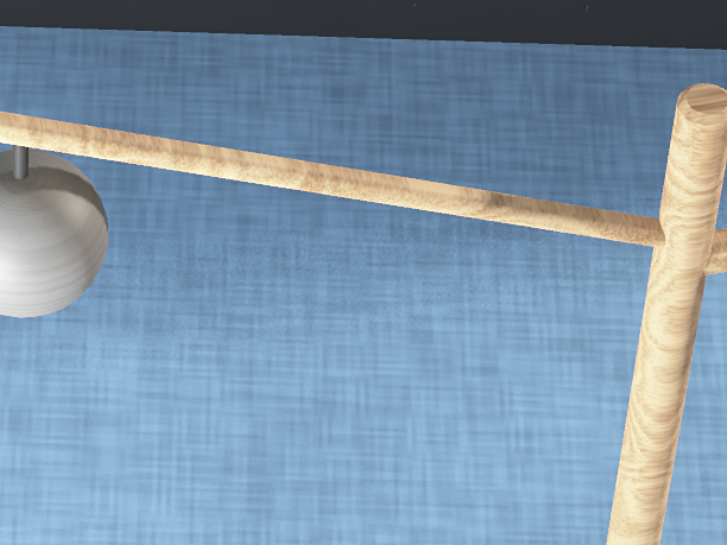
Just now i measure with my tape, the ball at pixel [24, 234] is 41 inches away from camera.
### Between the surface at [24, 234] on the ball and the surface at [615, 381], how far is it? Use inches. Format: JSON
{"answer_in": 19.1}

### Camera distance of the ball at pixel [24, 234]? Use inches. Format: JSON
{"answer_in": 41}

